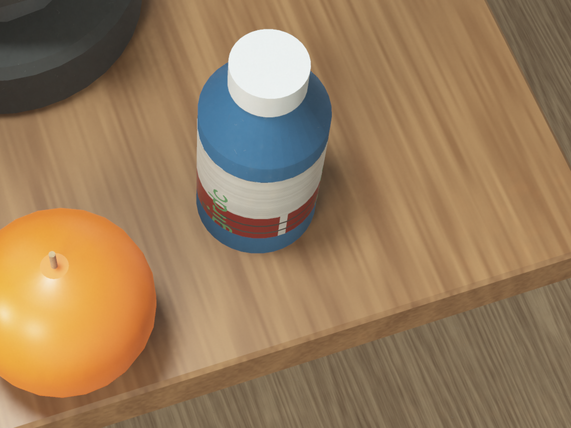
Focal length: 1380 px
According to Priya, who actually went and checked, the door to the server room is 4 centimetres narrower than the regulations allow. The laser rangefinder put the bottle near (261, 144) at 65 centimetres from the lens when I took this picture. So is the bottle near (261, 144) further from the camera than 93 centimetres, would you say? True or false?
False
